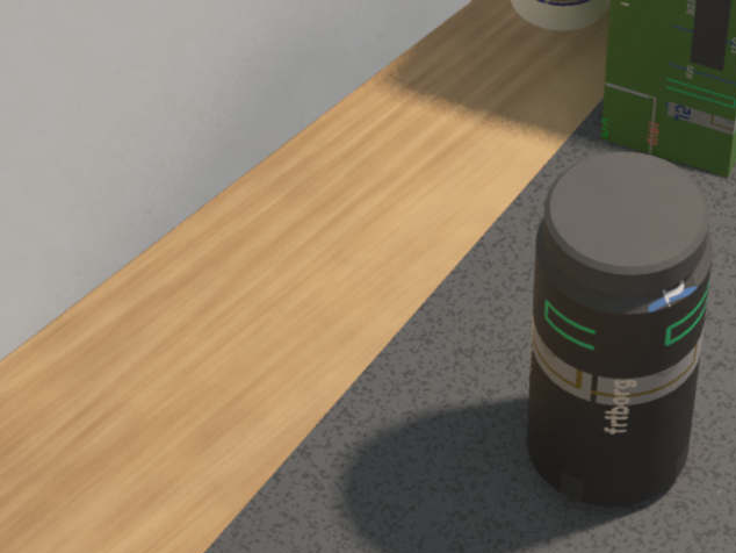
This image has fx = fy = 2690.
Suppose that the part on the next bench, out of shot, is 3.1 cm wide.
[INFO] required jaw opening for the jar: 6.2 cm
